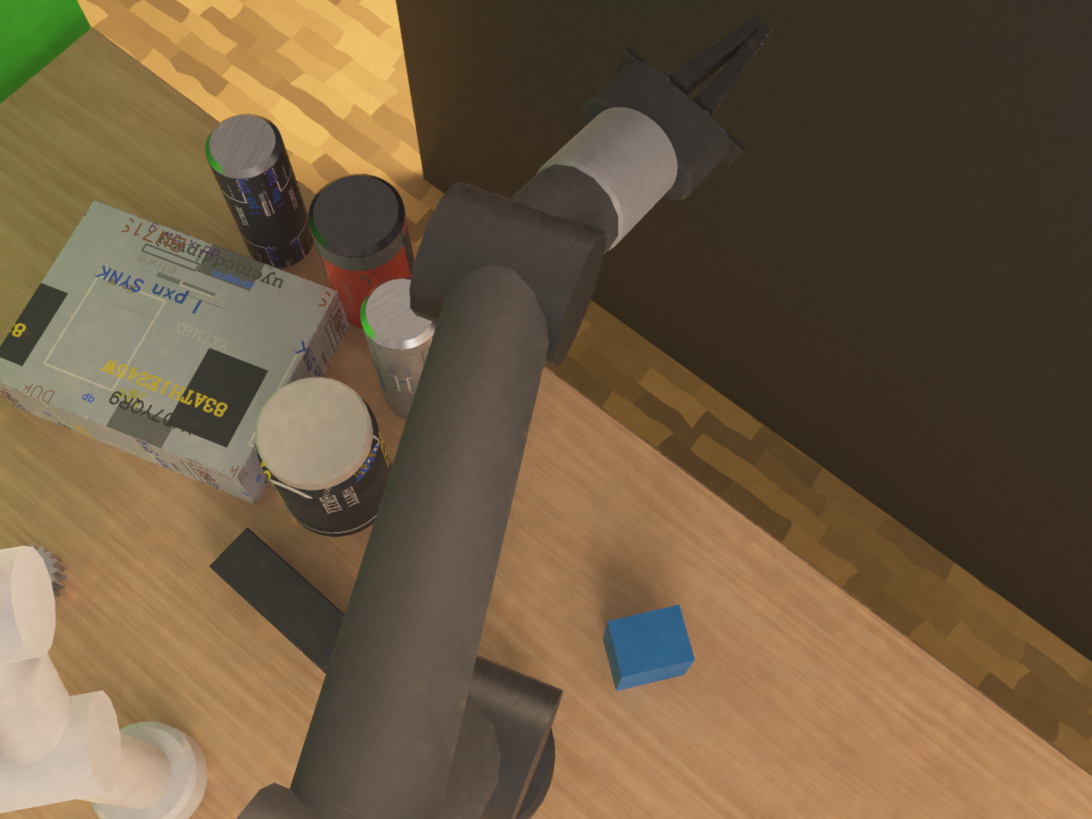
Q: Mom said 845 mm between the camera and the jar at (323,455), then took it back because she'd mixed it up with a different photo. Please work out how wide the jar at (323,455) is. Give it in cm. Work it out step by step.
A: Distance from the camera ≈ 75.2 cm
Edge pixels: (267, 477), (382, 437)
Size in the image = sqrt((382 - 267)^2 + (477 - 437)^2) = 122 px
Focal length ≈ 1170 px
Actual size = distance from the camera * size in the image / focal length = 75.2 * 122 / 1170 = 7.8 cm
